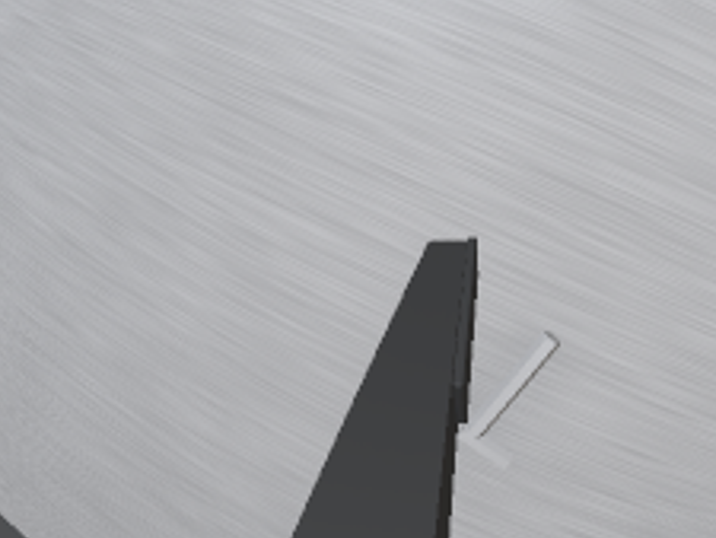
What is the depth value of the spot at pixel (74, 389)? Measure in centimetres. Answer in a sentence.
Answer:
The depth at the spot at pixel (74, 389) is 32.8 centimetres.
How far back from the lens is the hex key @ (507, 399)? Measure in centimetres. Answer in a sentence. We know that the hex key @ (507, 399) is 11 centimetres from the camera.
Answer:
The hex key @ (507, 399) is at a depth of 11 centimetres.
